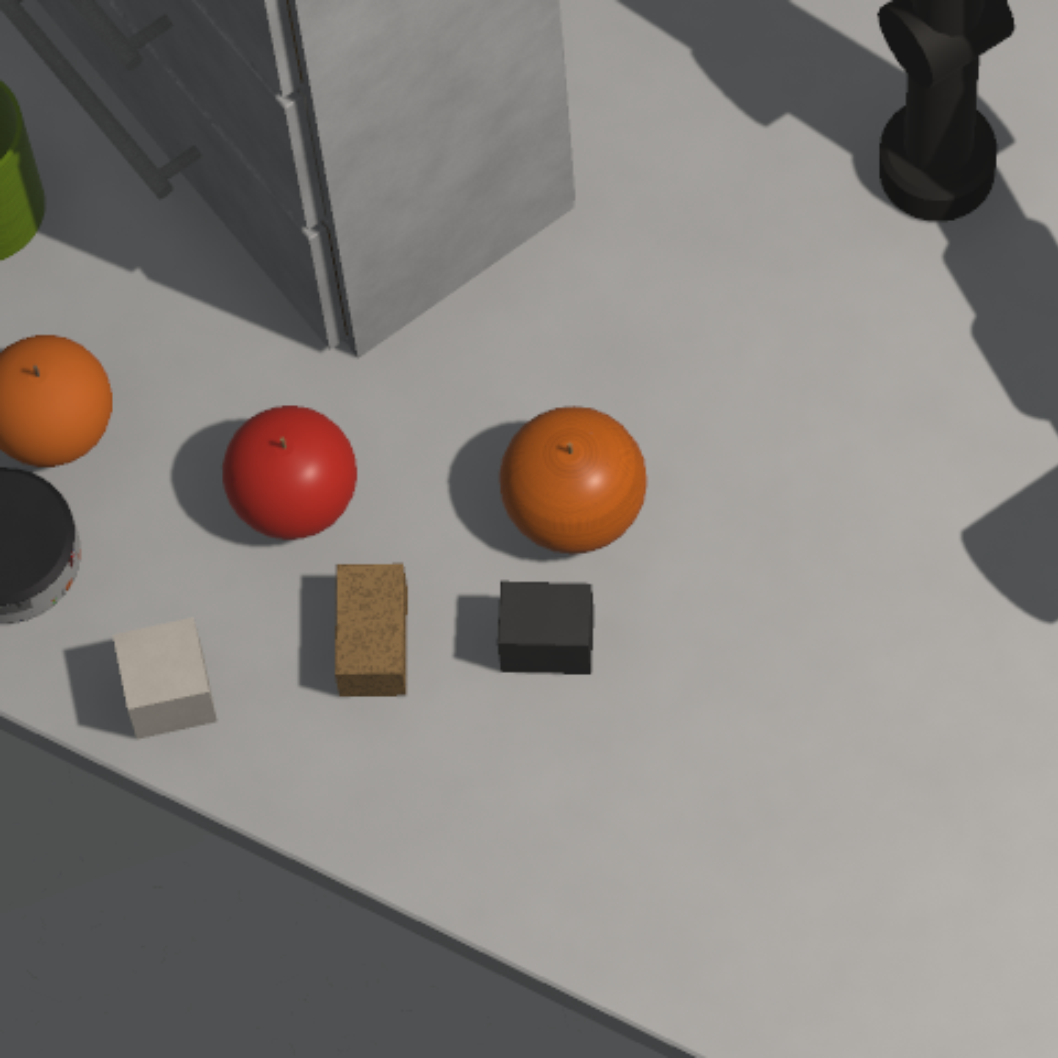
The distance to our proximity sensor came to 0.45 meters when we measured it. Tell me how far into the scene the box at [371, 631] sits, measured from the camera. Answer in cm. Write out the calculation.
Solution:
Real size ≈ 3.9 cm
Edge pixels: (336, 630), (406, 630)
Size in the image = 406 − 336 = 70 px
Focal length ≈ 5130 px
Depth = focal length × real size ÷ size in the image = 5130 × 3.9 ÷ 70 = 285.8 cm
